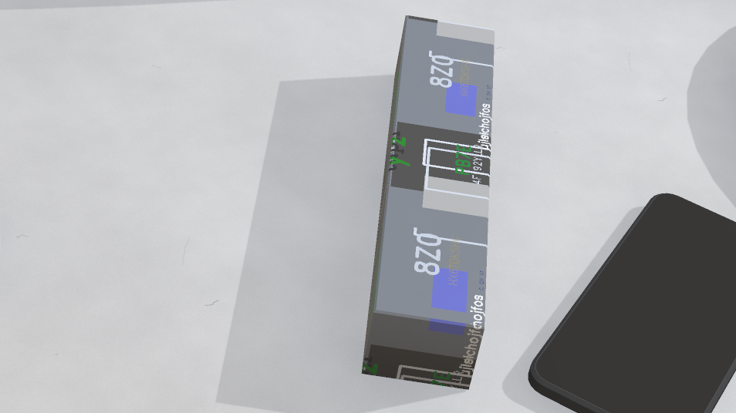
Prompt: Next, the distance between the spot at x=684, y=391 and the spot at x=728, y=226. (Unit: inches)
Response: 4.3

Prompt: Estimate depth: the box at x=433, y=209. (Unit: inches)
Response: 26.9

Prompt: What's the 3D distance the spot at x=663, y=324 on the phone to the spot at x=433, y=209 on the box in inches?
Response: 4.2

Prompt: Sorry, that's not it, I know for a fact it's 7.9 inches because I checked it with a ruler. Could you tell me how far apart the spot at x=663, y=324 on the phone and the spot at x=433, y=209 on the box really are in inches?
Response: 7.9

